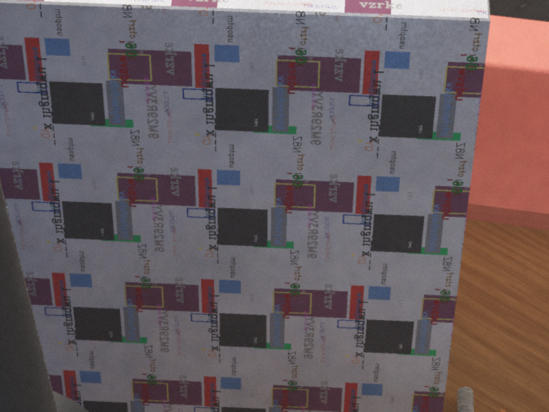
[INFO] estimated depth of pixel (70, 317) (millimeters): 754
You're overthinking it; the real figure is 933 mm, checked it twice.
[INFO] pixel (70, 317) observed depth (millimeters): 933
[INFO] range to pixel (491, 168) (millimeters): 1183
